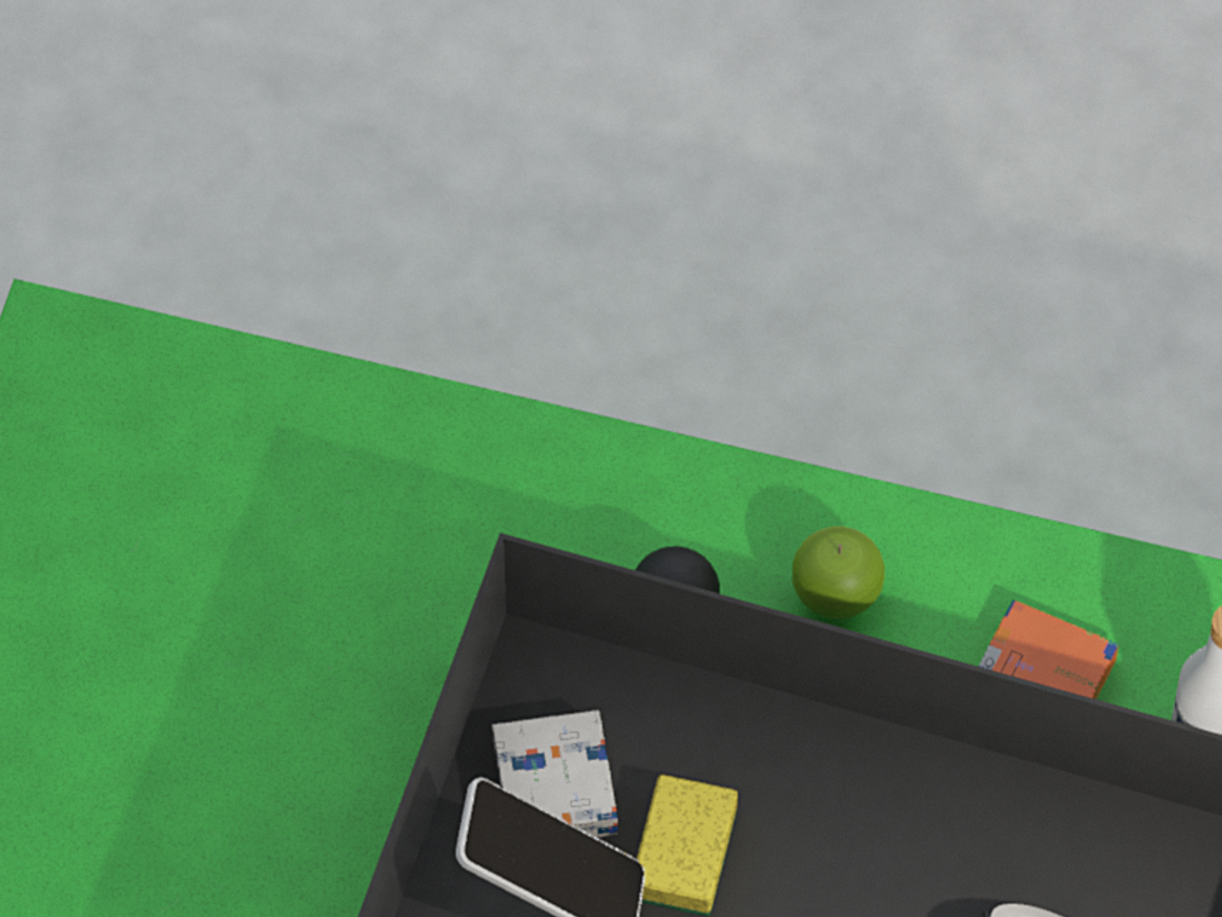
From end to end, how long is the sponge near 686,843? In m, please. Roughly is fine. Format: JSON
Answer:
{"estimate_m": 0.1}
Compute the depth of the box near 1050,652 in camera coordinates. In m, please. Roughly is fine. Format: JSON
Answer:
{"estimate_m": 4.3}
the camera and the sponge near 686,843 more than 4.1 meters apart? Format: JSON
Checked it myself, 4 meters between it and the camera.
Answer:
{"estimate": false}
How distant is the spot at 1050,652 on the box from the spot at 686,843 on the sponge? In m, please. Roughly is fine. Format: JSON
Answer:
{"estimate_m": 0.3}
